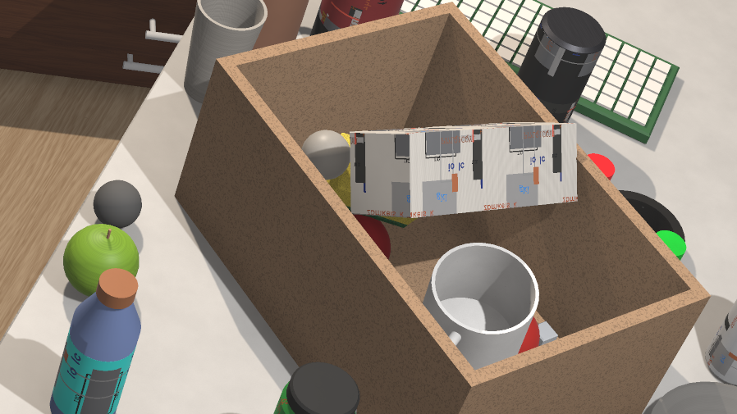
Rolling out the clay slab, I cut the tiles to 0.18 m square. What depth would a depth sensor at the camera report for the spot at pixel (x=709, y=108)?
roughly 2.18 m
